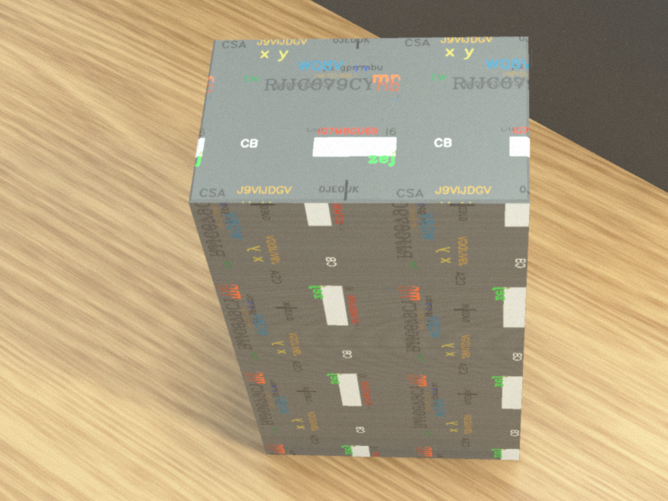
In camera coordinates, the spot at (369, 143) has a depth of 40 cm.
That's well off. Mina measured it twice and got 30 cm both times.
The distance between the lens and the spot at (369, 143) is 30 cm.
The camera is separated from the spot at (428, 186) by 29 cm.
